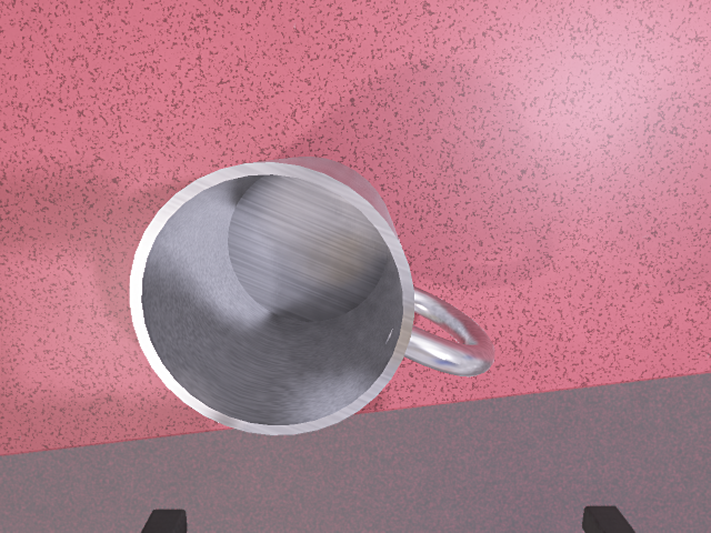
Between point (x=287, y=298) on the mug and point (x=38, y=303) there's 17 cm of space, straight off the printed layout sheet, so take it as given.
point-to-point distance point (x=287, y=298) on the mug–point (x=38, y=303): 17 cm
